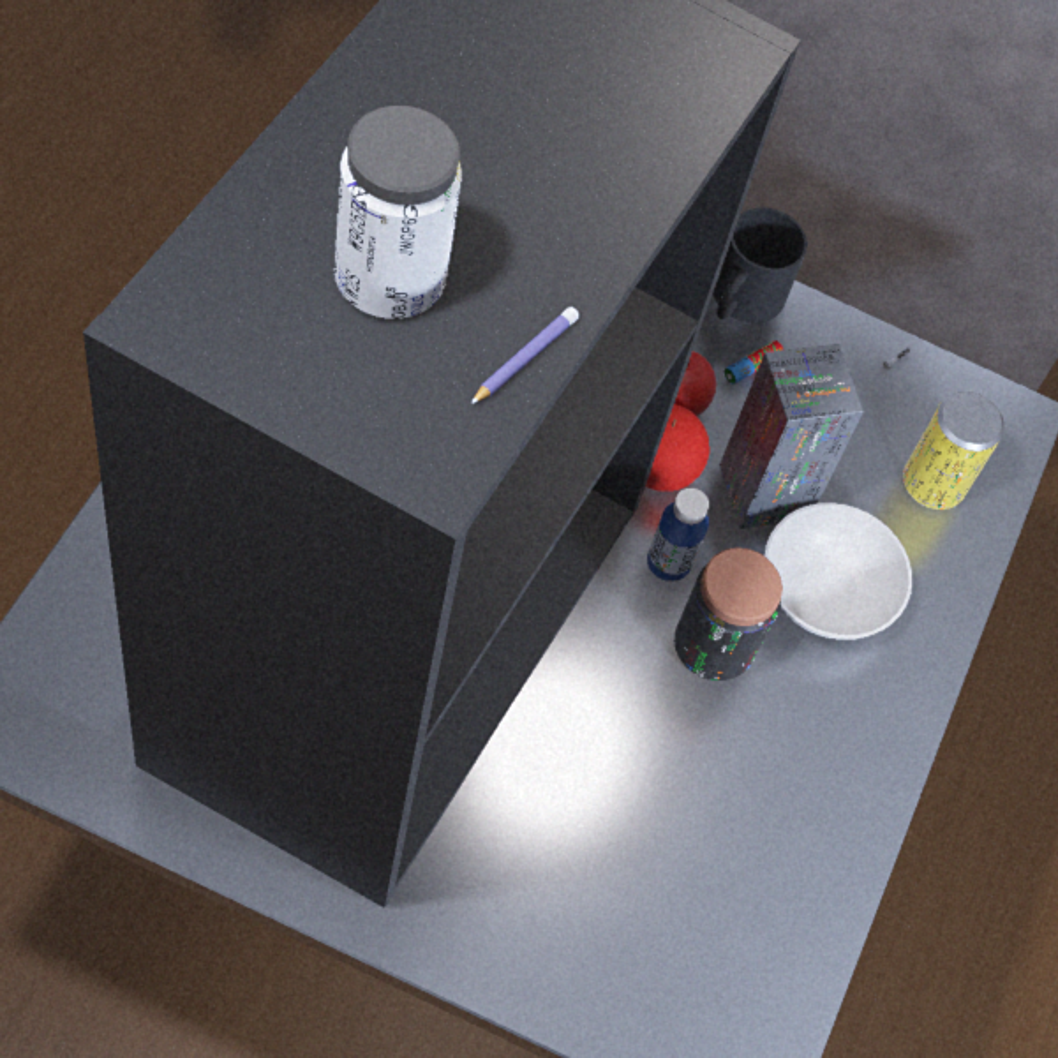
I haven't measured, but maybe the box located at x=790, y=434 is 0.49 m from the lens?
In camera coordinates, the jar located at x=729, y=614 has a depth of 1.7 m.
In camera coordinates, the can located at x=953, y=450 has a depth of 1.86 m.
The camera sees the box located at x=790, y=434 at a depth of 1.75 m.
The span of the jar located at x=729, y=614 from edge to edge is 0.07 m.
